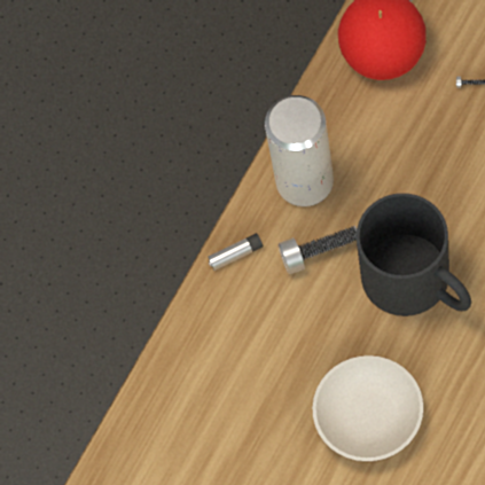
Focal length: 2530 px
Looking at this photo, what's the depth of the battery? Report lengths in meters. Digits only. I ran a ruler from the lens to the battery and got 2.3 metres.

2.3

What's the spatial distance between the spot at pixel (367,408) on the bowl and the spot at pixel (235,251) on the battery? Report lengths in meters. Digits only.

0.2

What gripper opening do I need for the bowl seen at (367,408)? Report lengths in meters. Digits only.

0.1

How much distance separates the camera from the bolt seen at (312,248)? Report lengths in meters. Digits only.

2.3

